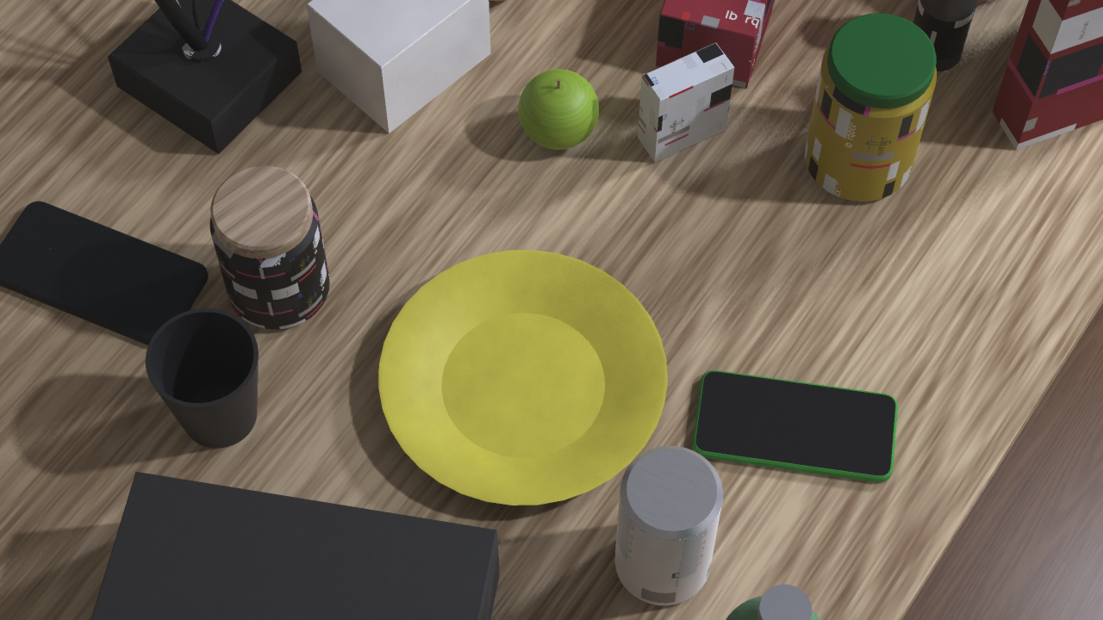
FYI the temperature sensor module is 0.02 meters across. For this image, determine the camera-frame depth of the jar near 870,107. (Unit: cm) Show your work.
Real size: about 8.1 cm
Edges: (815, 95), (925, 119)
Size in the image = sqrt((925 - 815)^2 + (119 - 95)^2) = 113 px
Focal length: about 2030 px
Depth = focal length * real size / size in the image = 2030 * 8.1 / 113 = 145.5 cm
